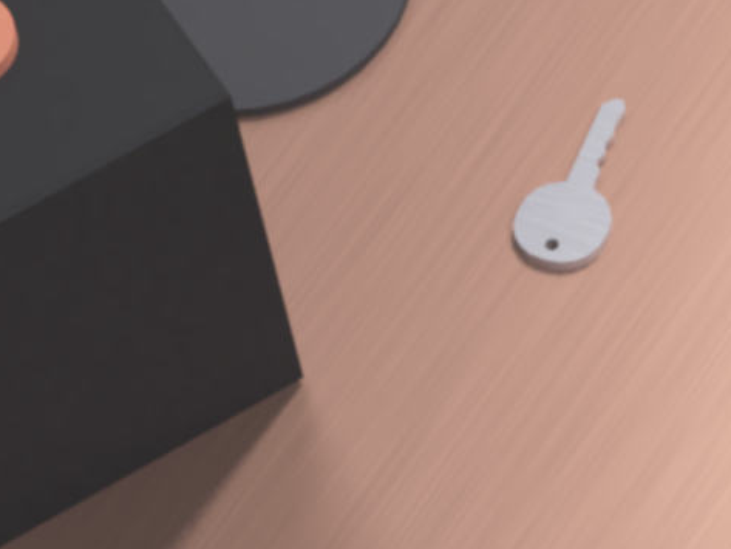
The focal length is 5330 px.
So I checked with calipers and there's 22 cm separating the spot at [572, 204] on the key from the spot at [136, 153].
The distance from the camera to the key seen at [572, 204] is 187 cm.
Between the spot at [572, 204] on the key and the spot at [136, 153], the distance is 22 cm.
